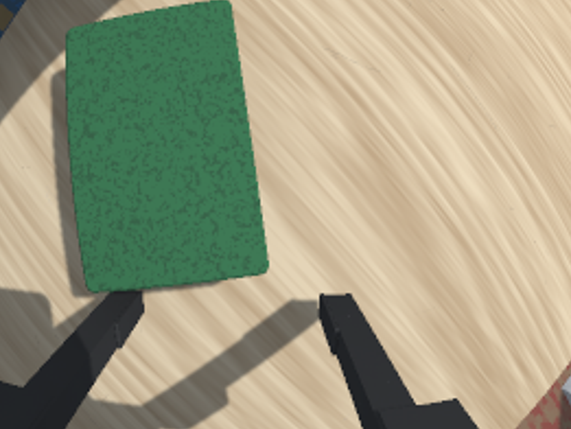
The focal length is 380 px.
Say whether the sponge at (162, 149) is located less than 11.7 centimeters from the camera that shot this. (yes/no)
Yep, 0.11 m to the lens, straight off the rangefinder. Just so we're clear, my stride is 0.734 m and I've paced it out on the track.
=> Yes.
